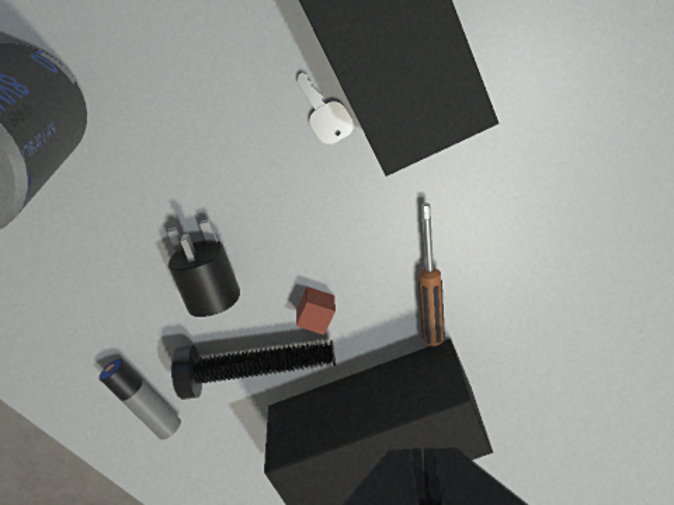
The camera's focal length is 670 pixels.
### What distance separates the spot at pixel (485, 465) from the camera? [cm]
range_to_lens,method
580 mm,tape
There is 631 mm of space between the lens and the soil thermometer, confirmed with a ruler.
58 cm.

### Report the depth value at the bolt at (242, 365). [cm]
48.6 cm.

